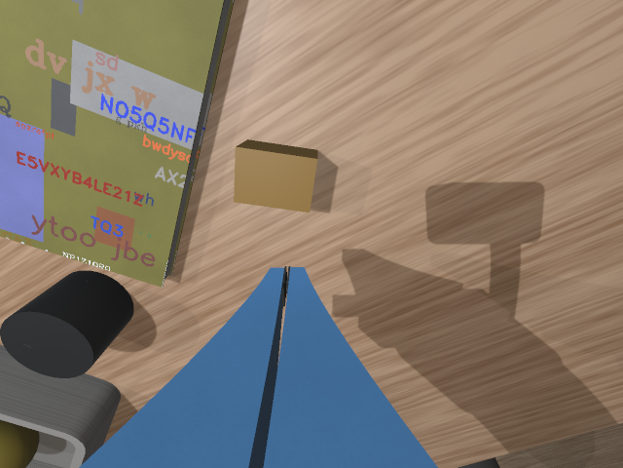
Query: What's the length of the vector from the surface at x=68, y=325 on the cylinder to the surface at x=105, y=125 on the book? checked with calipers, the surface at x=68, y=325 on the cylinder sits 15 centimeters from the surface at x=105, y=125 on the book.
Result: 15 centimeters
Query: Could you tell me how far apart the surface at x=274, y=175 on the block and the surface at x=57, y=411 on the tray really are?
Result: 32 centimeters
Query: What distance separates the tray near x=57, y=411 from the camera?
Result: 29 centimeters
